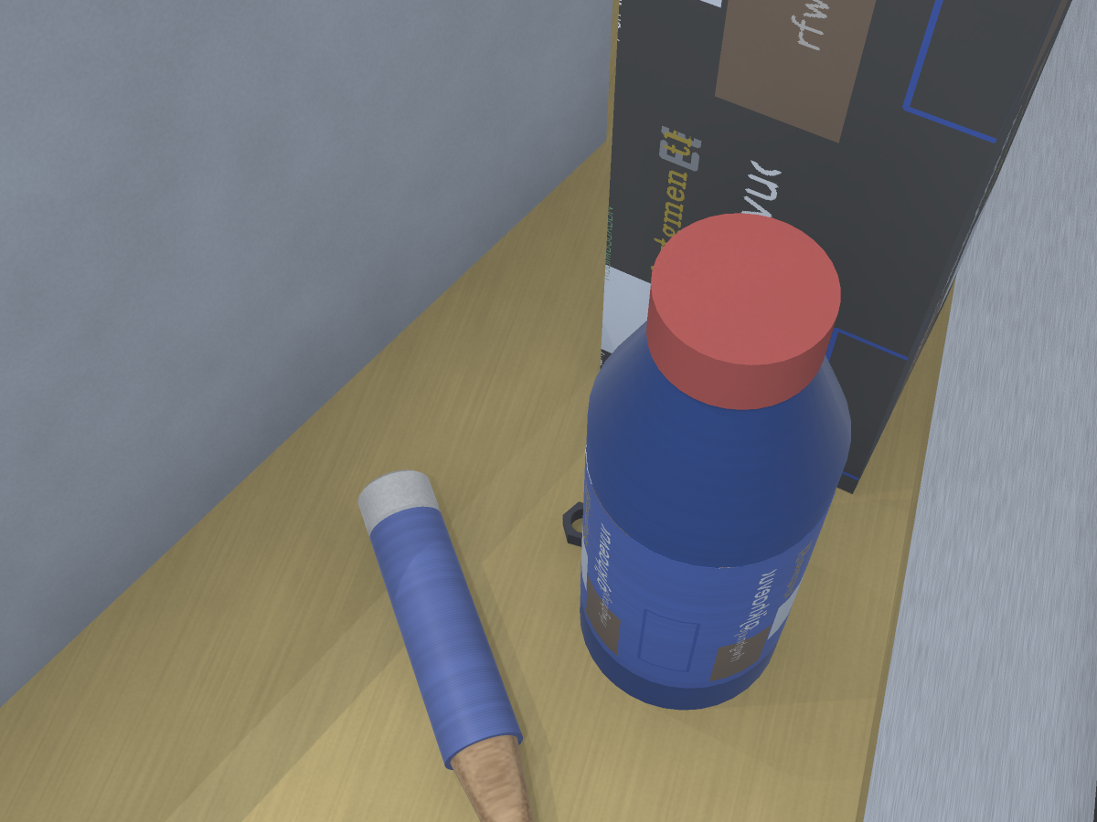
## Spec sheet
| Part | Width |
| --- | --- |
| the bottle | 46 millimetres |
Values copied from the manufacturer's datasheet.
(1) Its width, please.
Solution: 46 millimetres
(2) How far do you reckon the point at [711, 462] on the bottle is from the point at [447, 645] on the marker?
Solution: 100 millimetres
